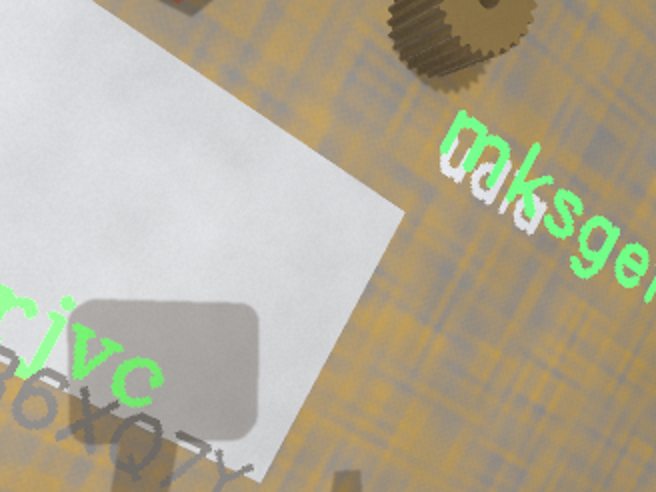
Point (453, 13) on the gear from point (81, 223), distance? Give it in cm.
10.5cm

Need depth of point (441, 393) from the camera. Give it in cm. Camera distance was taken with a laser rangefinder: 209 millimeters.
20.9cm

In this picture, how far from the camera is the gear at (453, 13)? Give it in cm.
17.8cm

